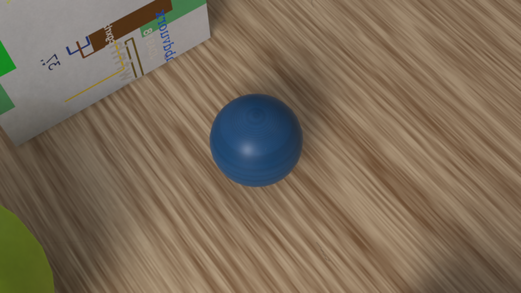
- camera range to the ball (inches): 8.1
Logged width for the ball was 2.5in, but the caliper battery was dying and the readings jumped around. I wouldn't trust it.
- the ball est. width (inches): 1.3
